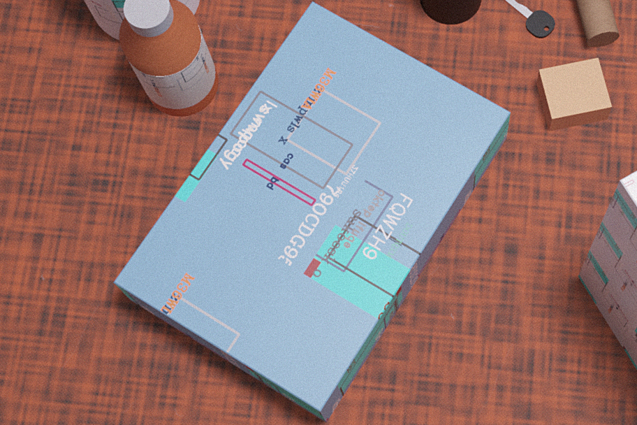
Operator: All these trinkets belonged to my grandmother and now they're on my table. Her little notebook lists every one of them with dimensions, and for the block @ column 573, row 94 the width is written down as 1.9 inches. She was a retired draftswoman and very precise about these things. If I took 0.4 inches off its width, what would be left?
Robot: 1.5 inches
